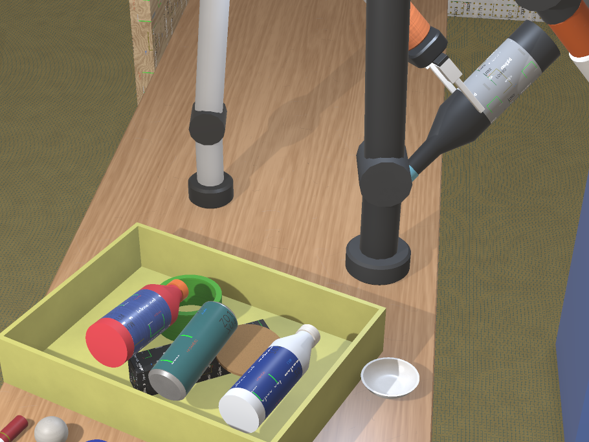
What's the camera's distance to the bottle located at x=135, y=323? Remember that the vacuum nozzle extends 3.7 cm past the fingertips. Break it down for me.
True size ≈ 6.0 cm
Endpoints: (124, 301), (154, 338)
Apparent size = √((154 - 124)² + (338 - 301)²) = 48 px
Focal length ≈ 1150 px
Depth = focal length · true size / apparent size = 1150 · 6.0 / 48 = 143.8 cm
